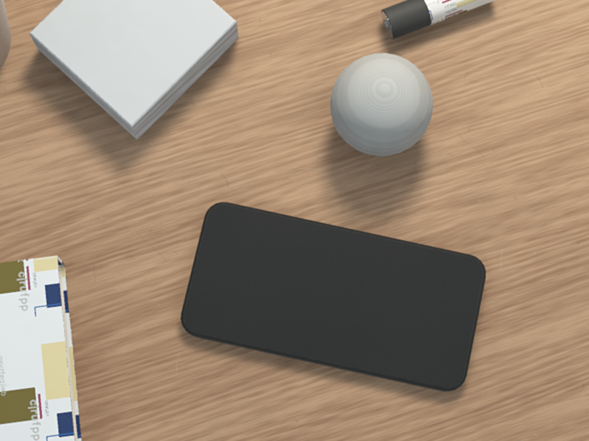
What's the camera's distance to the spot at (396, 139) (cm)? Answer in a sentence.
The spot at (396, 139) sits 72.1 centimetres from the camera.
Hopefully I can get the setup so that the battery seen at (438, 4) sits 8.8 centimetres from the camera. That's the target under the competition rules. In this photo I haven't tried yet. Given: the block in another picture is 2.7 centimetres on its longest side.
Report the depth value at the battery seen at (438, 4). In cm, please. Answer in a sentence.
Measured from the camera, the battery seen at (438, 4) is 76.4 centimetres away.
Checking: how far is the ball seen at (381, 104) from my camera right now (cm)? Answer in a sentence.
The scene depth at the ball seen at (381, 104) is 71.1 centimetres.
